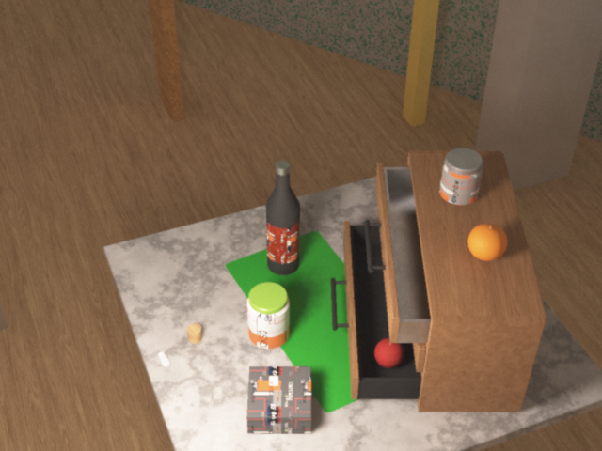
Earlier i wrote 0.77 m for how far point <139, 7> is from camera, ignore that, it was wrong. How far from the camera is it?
about 4.93 m

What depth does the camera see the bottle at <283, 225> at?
about 2.07 m

